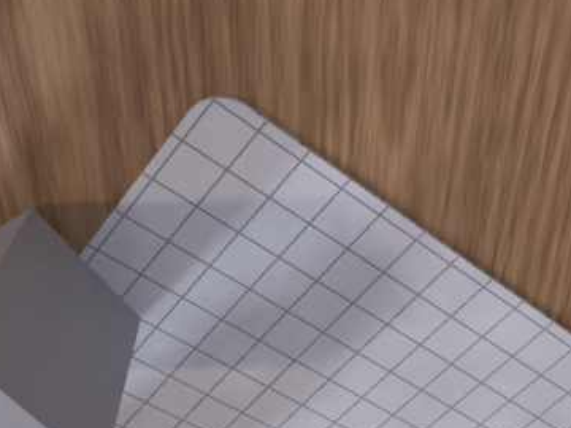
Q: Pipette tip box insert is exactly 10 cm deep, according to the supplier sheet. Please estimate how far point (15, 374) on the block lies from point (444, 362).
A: approximately 16.1 cm
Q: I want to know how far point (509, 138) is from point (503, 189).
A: approximately 1.9 cm
